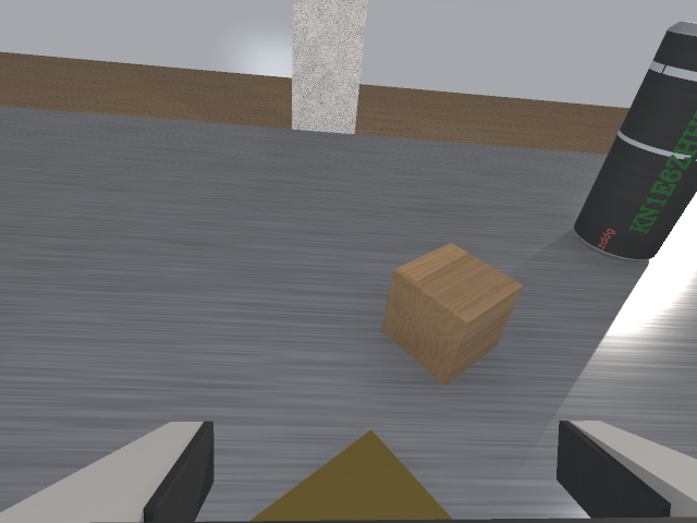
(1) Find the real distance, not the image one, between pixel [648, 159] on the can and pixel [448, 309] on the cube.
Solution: About 17.3 cm.
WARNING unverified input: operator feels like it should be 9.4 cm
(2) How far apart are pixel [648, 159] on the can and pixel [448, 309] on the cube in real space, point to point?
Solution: About 17.3 cm.
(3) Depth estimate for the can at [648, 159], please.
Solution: About 23.4 cm.
